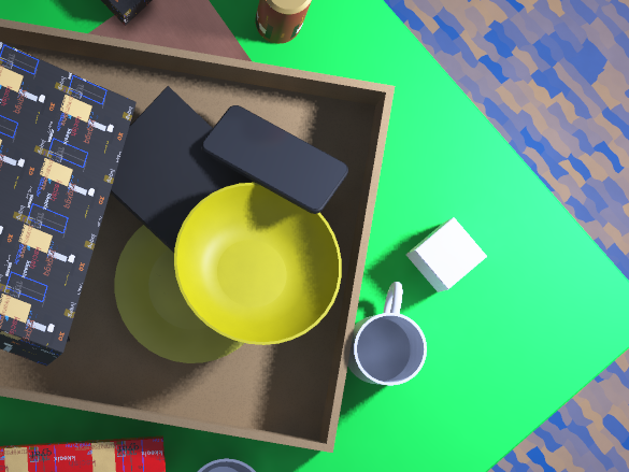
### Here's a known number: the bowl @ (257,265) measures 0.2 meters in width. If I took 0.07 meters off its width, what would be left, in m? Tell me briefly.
That comes to 0.13 meters.

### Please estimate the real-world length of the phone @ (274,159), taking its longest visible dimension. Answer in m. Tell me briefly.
0.17 meters end to end.

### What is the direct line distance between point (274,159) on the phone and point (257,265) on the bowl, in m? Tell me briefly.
It comes to 0.13 meters.

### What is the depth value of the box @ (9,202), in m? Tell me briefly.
1.47 meters from the camera.

